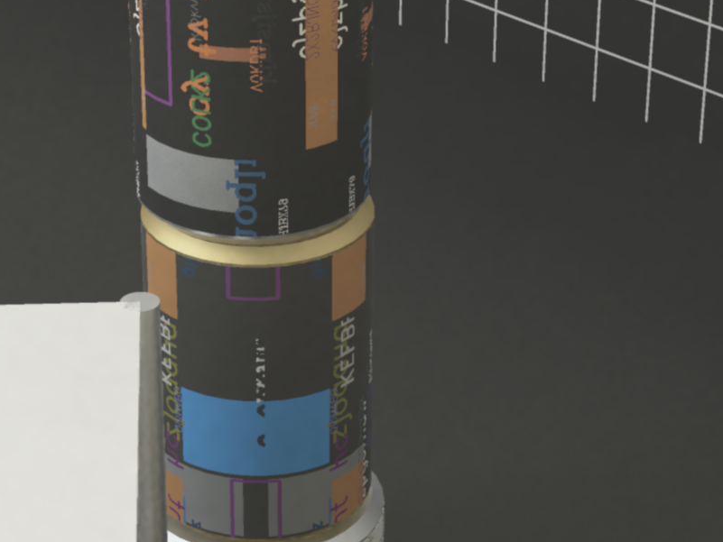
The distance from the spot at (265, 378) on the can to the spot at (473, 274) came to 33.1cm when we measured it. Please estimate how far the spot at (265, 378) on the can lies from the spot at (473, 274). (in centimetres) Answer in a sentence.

A straight line from the spot at (265, 378) on the can to the spot at (473, 274) would be 33.1 cm long.

